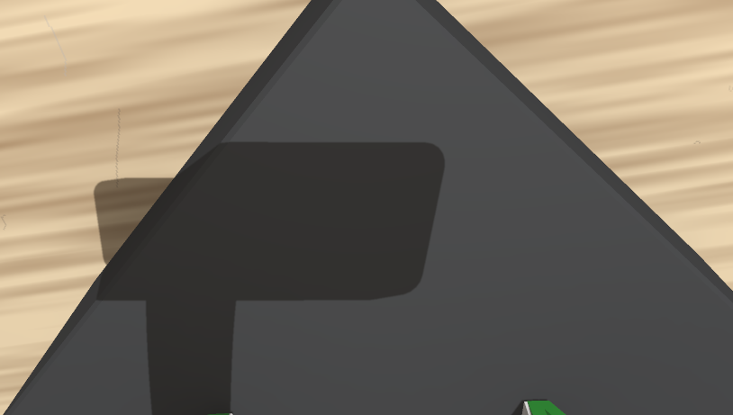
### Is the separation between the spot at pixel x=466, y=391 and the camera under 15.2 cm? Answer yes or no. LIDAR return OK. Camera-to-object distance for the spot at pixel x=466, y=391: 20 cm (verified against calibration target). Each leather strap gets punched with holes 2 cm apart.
No.

